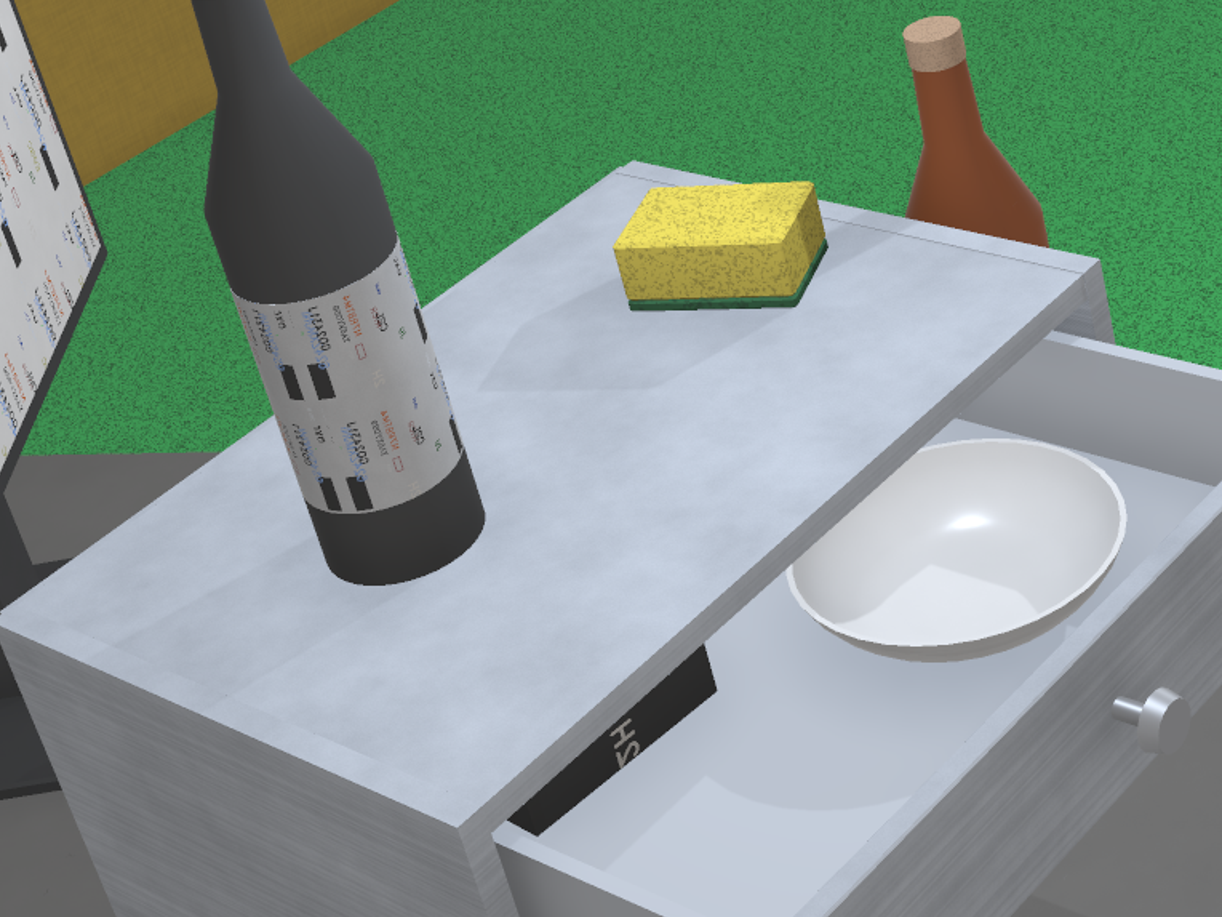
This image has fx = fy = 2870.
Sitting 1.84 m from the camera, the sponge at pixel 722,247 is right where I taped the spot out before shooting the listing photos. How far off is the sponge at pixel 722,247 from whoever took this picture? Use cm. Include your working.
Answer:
Distance = 184.0 cm (as stated)
No estimate is needed, so the answer is 184.0 cm.
